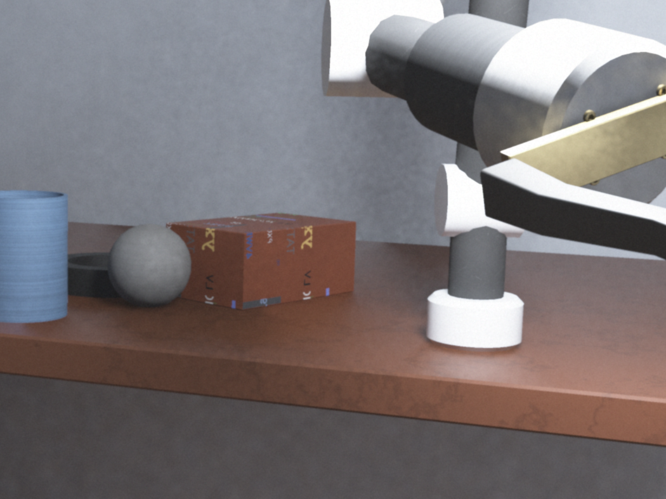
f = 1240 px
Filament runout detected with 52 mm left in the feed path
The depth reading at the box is 1023 mm.
